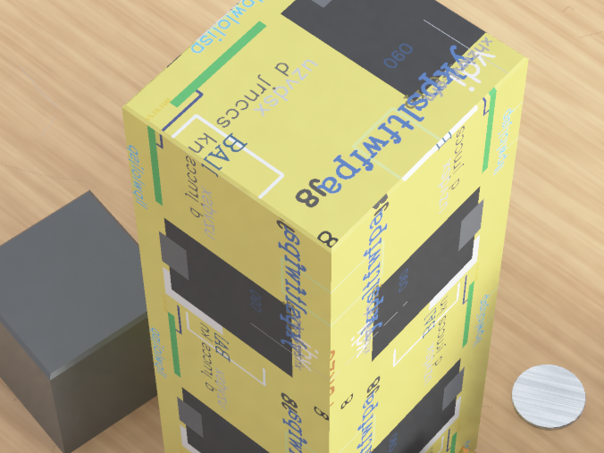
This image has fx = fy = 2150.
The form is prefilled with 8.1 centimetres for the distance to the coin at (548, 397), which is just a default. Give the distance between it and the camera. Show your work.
Real size ≈ 2.5 cm
Edges: (511, 397), (585, 397)
Size in the image = 585 − 511 = 74 px
Distance from the camera = focal length × real size / size in the image = 2150 × 2.5 / 74 = 72.6 cm
